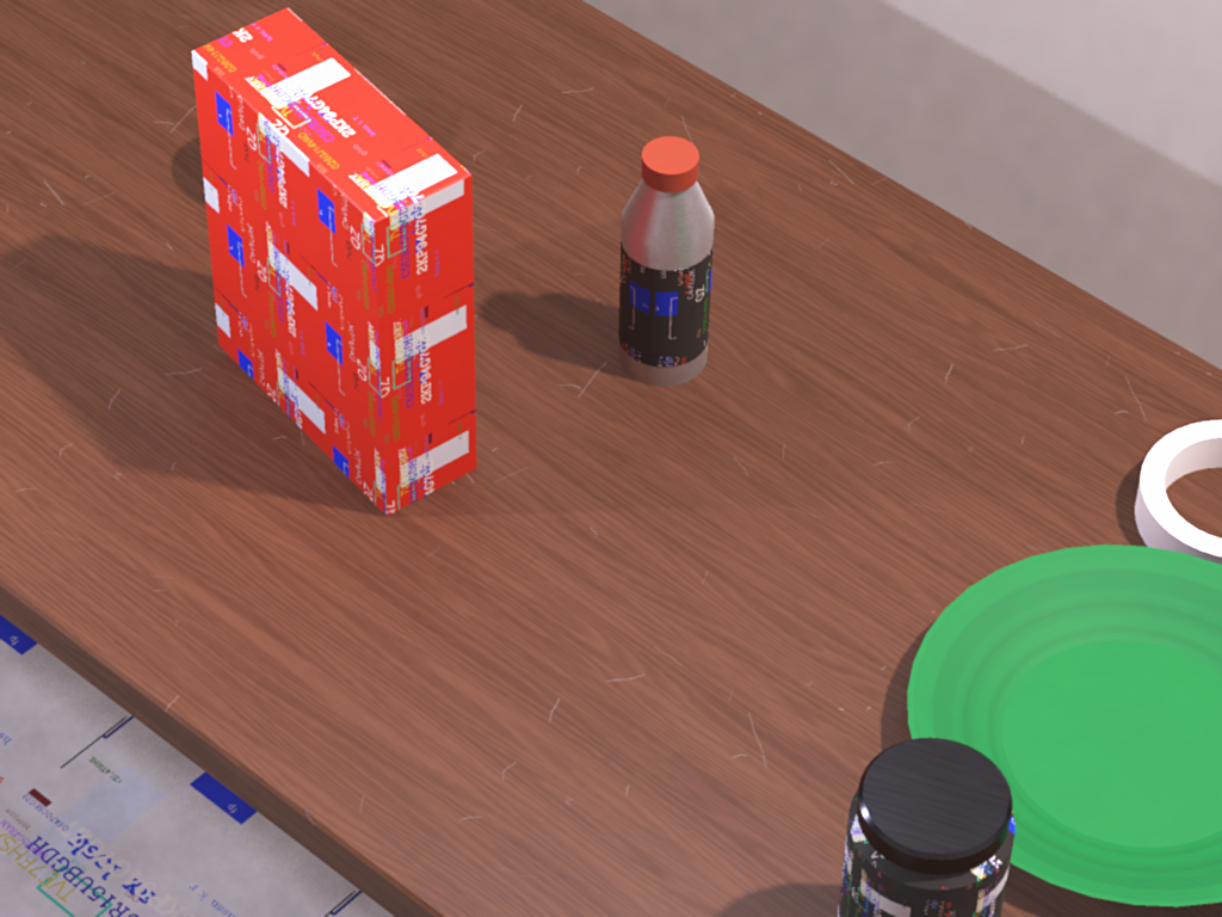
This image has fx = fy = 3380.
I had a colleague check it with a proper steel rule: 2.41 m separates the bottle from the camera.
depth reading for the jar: 2.01 m
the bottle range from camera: 2.41 m
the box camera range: 2.27 m
